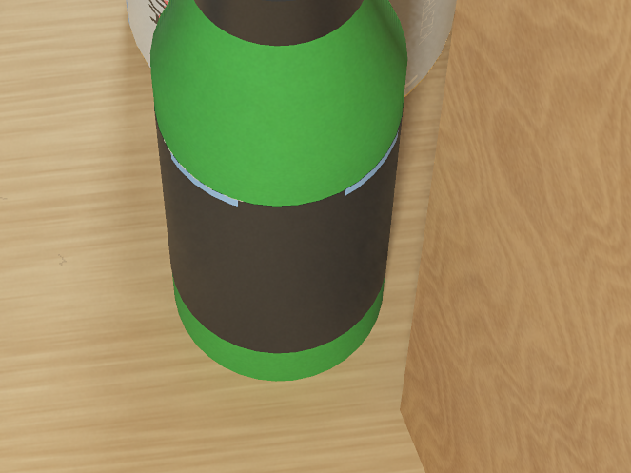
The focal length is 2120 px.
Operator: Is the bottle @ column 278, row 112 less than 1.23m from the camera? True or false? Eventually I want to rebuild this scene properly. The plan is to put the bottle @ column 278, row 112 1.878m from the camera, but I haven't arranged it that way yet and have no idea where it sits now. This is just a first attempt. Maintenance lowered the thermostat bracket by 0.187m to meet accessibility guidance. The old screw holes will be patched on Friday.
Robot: true
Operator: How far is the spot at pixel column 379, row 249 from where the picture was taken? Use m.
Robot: 0.409m, roughly.
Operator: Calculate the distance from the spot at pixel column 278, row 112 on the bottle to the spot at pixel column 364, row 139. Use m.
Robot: roughly 0.019m
